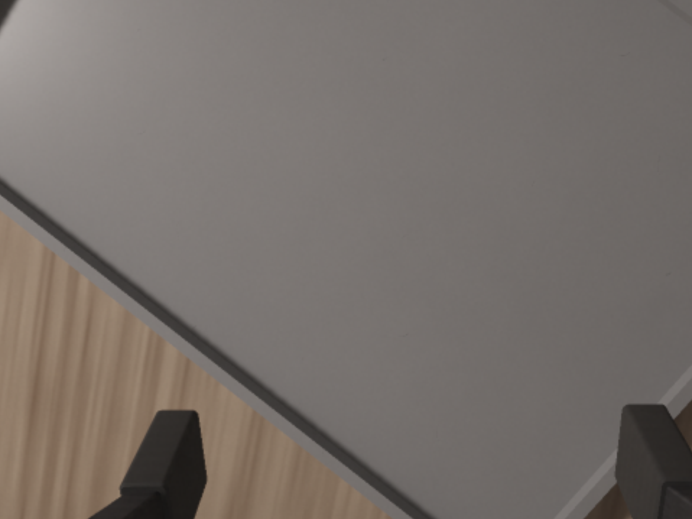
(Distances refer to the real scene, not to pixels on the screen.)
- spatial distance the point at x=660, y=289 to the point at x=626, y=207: 3 cm
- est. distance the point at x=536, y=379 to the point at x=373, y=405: 6 cm
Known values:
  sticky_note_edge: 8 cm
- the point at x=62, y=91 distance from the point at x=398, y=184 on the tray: 13 cm
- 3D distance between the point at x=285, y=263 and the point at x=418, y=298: 5 cm
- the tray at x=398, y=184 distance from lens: 27 cm
